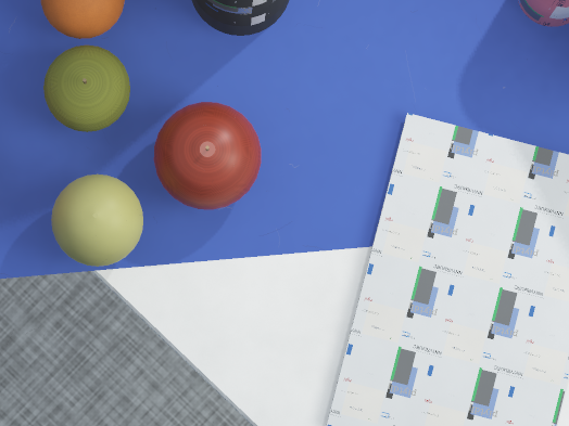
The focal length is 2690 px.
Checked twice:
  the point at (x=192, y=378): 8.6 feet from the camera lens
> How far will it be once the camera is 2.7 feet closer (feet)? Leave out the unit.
5.9
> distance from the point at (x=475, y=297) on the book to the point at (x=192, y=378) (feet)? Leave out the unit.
2.3
